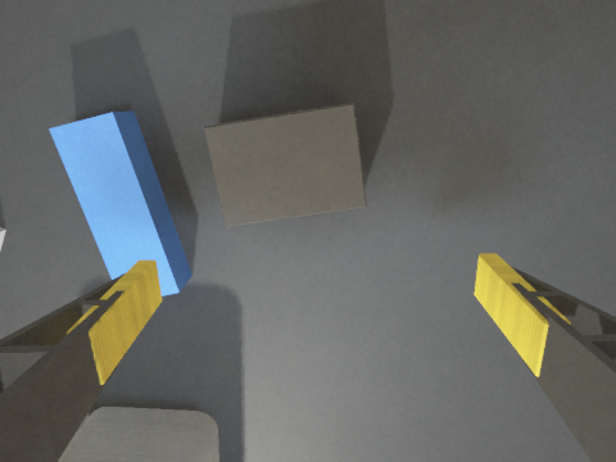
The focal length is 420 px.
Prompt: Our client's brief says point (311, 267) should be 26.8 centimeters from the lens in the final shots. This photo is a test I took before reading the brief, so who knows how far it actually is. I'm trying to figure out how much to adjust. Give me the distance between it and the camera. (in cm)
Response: 21.1 centimeters

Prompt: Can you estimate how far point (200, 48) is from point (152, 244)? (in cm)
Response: 8.9 centimeters

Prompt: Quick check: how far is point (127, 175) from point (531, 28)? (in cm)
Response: 18.2 centimeters

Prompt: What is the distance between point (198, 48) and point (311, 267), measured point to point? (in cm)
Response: 11.3 centimeters

